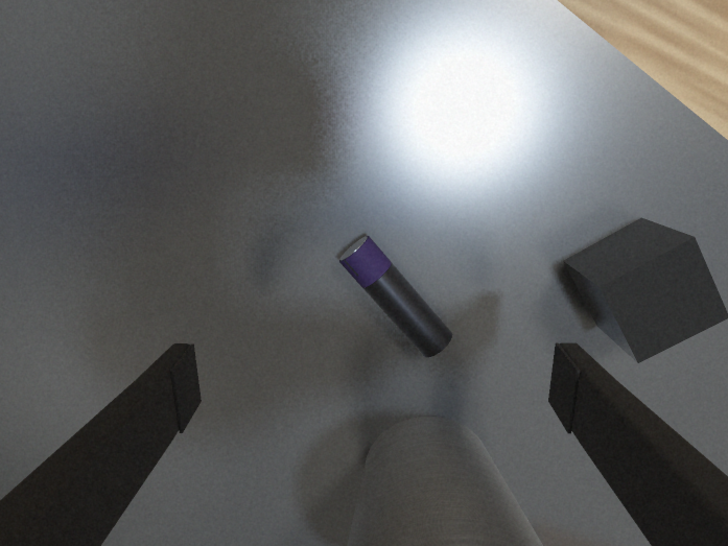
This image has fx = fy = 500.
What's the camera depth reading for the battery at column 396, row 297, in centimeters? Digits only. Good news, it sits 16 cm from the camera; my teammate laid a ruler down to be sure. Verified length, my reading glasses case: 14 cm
16

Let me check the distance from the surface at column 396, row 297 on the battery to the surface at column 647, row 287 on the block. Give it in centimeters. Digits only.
7

